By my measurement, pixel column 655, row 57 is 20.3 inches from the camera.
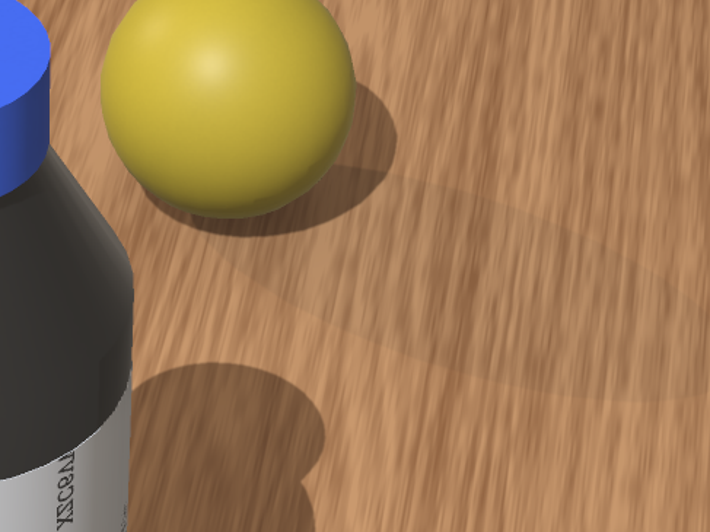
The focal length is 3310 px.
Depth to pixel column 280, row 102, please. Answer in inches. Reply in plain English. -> The scene depth at pixel column 280, row 102 is 17.9 inches.
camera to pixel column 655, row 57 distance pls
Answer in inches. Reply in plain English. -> The range from the camera to pixel column 655, row 57 is 20.3 inches.
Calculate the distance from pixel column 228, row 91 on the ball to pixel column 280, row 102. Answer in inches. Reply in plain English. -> Measured point to point, pixel column 228, row 91 on the ball and pixel column 280, row 102 are 0.3 inches apart.
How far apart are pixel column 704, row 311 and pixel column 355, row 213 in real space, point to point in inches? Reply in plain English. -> Going straight from pixel column 704, row 311 to pixel column 355, row 213 covers 2.1 inches.
